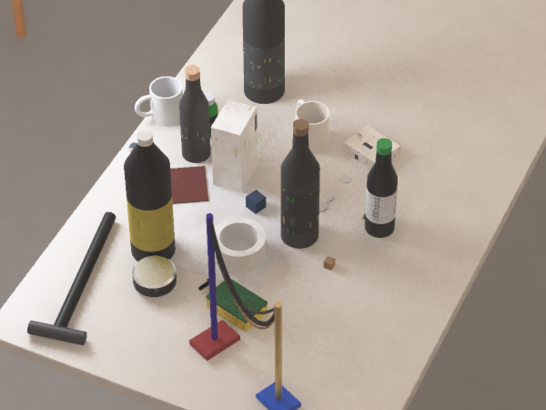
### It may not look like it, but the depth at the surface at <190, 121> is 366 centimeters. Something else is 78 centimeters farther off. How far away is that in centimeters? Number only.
444

